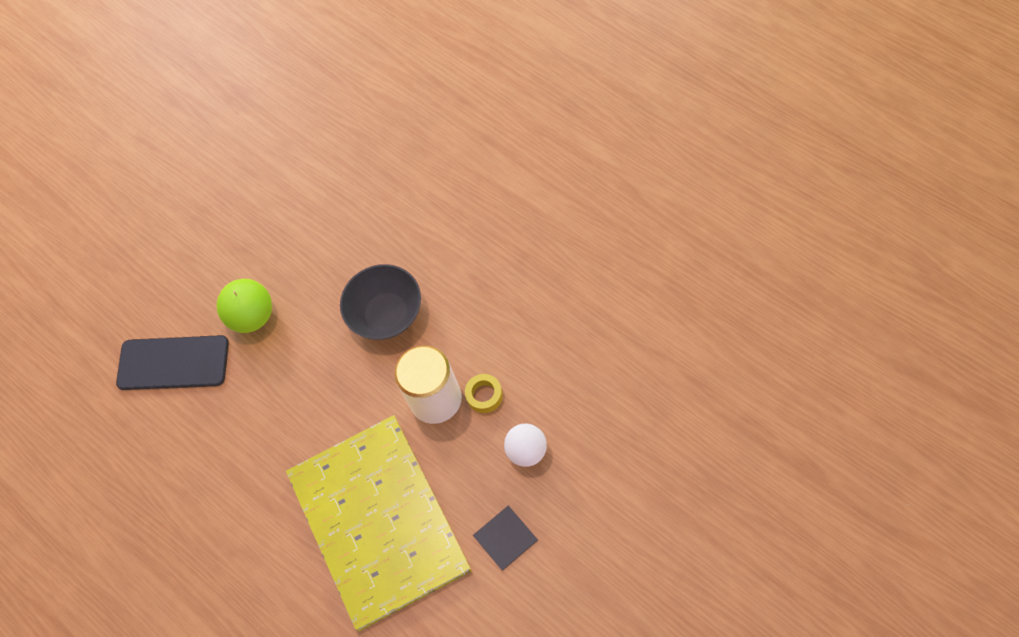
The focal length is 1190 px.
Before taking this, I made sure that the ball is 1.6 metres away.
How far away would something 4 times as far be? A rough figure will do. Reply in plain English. Going by the figure you gave, it's 6.4 metres.
